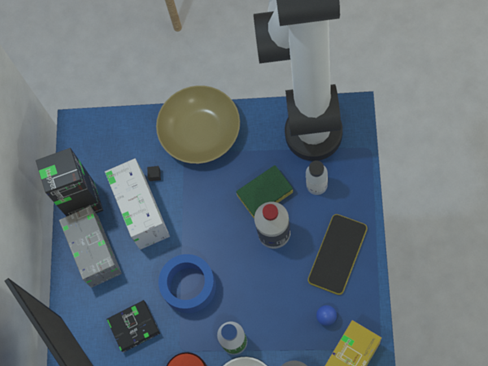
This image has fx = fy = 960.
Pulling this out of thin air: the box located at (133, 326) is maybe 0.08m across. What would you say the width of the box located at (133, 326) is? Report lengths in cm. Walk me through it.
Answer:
Depth ≈ 190.1 cm
Edges: (114, 335), (152, 316)
Span in pixels = √((152 − 114)² + (335 − 316)²) = 42 px
Real span = depth × span in pixels / focal length = 190.1 × 42 / 960 = 8.3 cm
